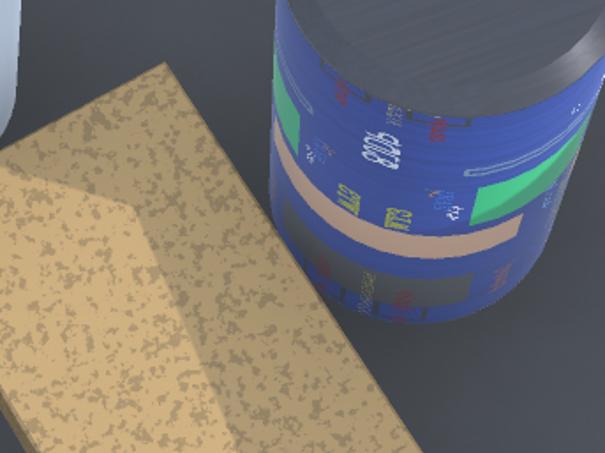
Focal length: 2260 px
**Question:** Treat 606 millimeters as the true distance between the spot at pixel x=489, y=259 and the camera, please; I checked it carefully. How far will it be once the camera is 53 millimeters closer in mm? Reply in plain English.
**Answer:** That would be 553 millimeters.

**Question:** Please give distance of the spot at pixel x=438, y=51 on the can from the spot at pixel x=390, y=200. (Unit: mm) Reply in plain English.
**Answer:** I get 62 millimeters.

